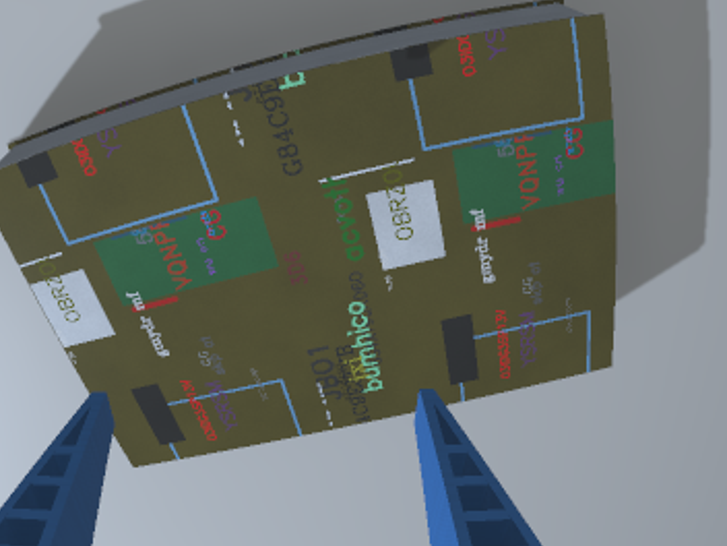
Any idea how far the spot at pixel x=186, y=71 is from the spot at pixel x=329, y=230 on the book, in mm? 68
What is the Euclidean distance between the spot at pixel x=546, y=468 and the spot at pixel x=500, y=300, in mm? 135
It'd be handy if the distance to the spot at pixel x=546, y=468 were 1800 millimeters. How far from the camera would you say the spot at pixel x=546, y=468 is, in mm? 314
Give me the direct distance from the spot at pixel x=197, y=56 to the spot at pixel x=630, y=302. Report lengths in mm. 193
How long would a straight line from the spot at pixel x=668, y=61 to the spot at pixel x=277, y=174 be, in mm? 144
